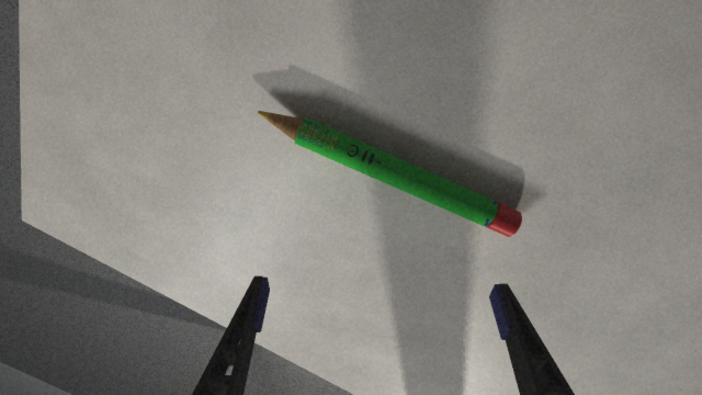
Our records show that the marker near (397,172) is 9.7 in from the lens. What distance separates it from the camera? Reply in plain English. Along the camera's viewing axis, the marker near (397,172) is 9.7 in out.
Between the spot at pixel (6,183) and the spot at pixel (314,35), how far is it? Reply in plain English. Measured in 3D, the distance from the spot at pixel (314,35) to the spot at pixel (6,183) is 117.9 in.
